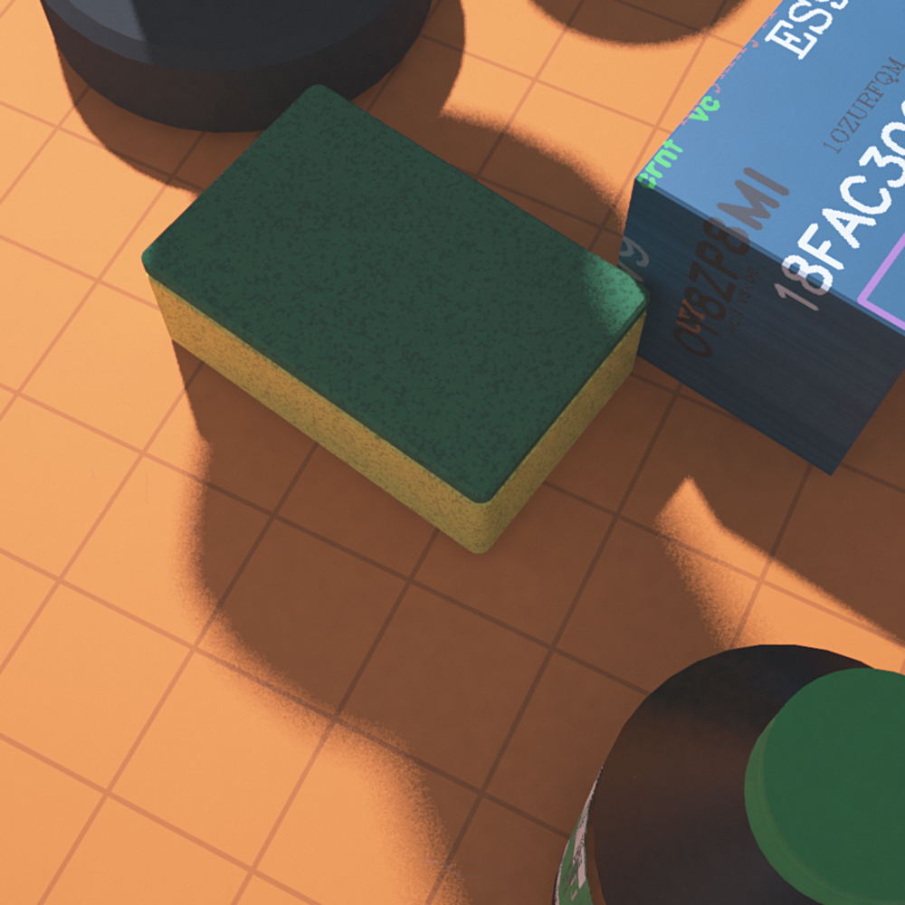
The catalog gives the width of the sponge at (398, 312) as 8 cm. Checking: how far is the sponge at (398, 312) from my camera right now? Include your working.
True size ≈ 8.0 cm (your figure)
Edge pixels: (302, 431), (479, 182)
Size in the image = √((479 − 302)² + (431 − 182)²) = 305 px
Focal length ≈ 1380 px
Distance = focal length × true size ÷ size in the image = 1380 × 8.0 ÷ 305 = 36.2 cm
